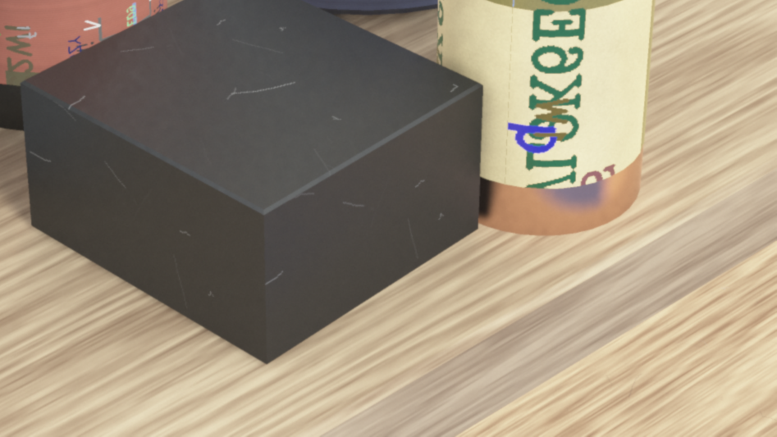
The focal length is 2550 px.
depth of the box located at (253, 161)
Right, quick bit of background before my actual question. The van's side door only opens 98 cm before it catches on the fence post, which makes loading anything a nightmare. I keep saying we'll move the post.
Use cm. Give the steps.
Physical span ≈ 10.5 cm
Endpoints: (81, 51), (431, 258)
Span in the image = √((431 - 81)² + (258 - 51)²) = 407 px
Distance from the camera = focal length × physical span / span in the image = 2550 × 10.5 / 407 = 65.8 cm
